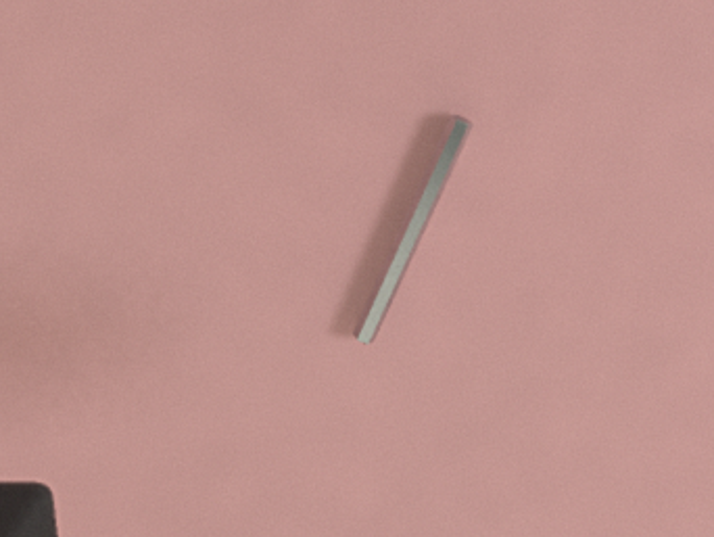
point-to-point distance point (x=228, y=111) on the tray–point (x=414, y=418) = 6.9 cm.
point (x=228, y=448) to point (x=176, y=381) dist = 1.8 cm.
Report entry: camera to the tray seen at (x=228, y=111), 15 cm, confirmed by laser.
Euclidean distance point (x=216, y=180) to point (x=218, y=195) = 0.3 cm.
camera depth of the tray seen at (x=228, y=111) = 15 cm.
